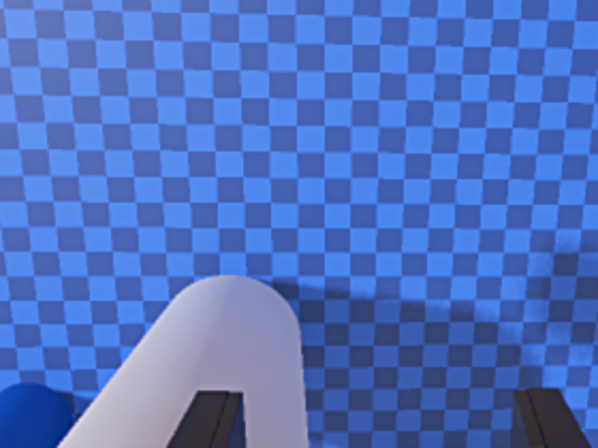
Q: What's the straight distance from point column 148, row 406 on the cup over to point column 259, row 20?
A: 125 millimeters
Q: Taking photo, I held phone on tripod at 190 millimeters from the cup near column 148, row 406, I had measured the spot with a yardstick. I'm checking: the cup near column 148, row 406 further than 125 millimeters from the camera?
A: Yes
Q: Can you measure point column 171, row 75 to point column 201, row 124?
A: 20 millimeters
